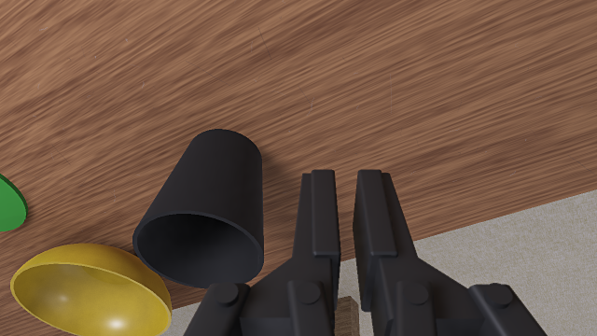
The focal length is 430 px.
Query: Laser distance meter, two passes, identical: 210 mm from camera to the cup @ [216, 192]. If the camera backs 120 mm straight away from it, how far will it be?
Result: 330 mm
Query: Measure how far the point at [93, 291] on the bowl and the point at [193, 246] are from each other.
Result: About 187 mm
